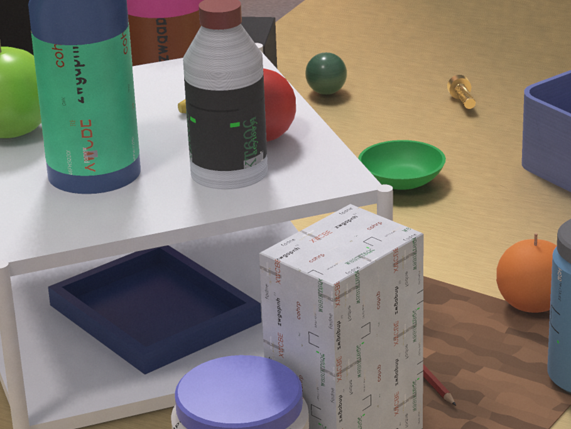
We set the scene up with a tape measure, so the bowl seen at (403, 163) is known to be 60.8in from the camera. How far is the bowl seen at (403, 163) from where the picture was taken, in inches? 60.8
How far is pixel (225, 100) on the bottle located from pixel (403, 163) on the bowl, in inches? 15.6
